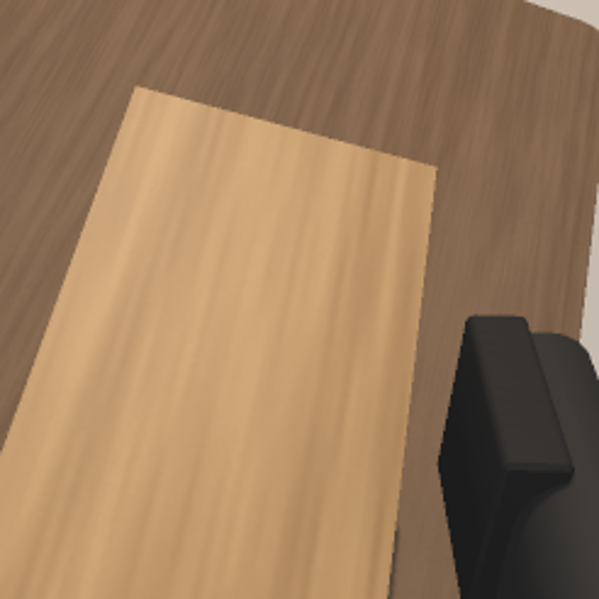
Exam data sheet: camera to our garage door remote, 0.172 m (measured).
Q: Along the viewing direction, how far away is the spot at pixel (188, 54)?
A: 0.206 m.
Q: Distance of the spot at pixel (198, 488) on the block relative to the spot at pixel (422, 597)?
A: 0.069 m.
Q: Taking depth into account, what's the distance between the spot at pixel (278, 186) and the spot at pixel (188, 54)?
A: 0.089 m.
